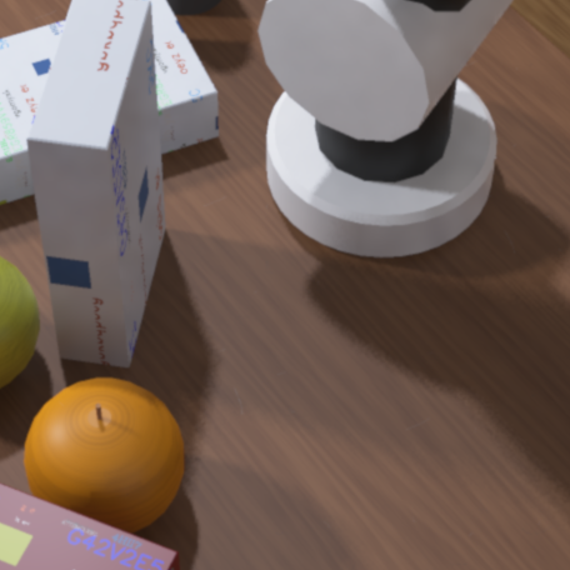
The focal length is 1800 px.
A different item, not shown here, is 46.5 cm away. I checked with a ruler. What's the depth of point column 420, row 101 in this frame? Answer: 87.5 cm.
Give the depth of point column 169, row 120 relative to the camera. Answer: 100.7 cm.
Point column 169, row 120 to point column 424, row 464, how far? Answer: 24.9 cm.
